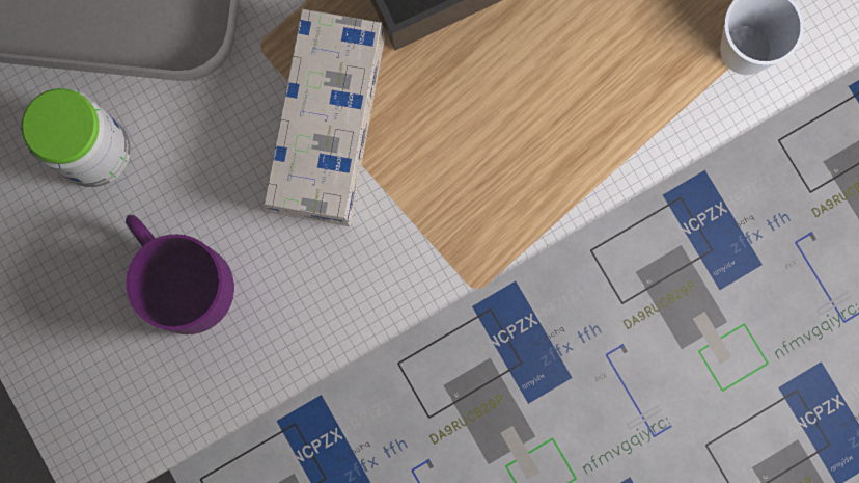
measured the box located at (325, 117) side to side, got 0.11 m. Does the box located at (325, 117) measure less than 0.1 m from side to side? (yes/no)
no
